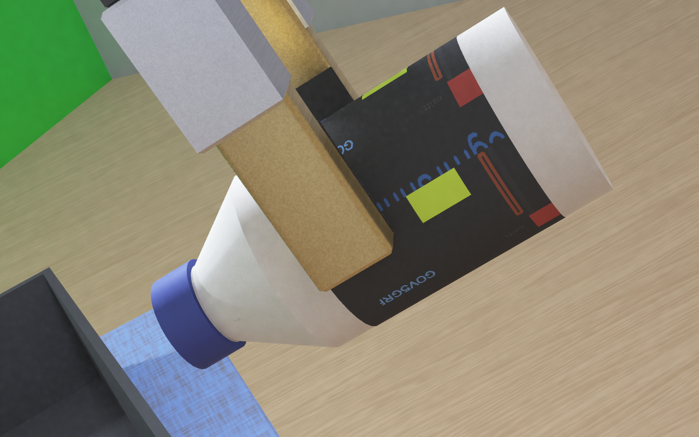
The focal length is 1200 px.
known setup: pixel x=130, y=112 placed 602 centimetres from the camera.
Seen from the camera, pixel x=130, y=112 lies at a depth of 602 centimetres.
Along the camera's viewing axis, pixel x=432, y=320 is 317 centimetres out.
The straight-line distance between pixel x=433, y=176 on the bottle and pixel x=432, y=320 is 278 centimetres.
